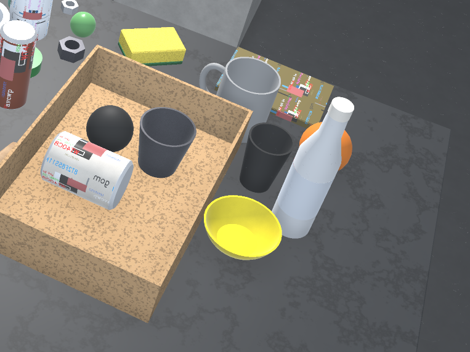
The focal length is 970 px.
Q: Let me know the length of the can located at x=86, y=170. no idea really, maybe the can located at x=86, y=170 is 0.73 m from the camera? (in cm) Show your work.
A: Distance: about 131.2 cm
Edge pixels: (46, 152), (126, 187)
Apparent span = sqrt((126 - 46)^2 + (187 - 152)^2) = 87 px
True span = distance * apparent span / focal length = 131.2 * 87 / 970 = 11.8 cm
